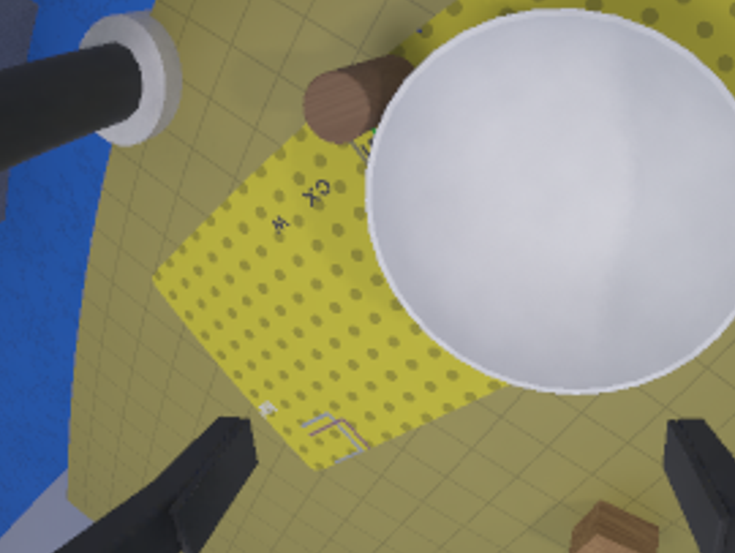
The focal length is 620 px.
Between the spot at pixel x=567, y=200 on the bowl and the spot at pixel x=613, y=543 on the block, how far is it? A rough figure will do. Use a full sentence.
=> Taking depth into account, the spot at pixel x=613, y=543 on the block and the spot at pixel x=567, y=200 on the bowl are 24 cm apart.
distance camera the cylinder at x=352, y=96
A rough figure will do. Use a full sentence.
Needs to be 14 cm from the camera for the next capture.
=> Relative to the camera, the cylinder at x=352, y=96 sits at a depth of 27 cm.
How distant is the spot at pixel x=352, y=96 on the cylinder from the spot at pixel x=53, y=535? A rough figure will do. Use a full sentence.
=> As the crow flies, the spot at pixel x=352, y=96 on the cylinder to the spot at pixel x=53, y=535 is 152 cm.
